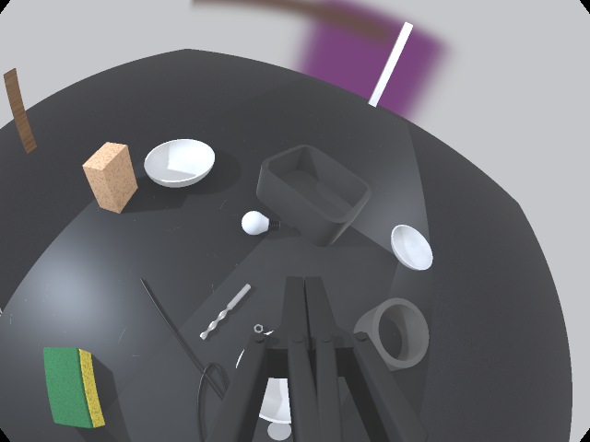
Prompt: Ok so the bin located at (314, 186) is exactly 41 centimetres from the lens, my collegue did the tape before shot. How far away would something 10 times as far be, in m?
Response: 4.1

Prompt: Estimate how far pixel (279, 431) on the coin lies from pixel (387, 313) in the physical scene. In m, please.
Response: 0.2

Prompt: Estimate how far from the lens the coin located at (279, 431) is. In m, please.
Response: 0.156

